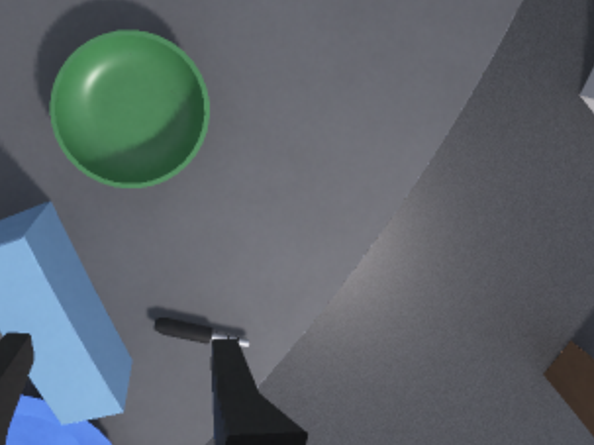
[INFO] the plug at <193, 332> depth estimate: 33.4 centimeters
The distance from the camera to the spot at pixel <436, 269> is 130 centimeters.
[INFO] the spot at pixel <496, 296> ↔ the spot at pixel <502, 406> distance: 51.6 centimeters
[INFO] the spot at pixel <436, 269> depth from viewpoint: 130 centimeters
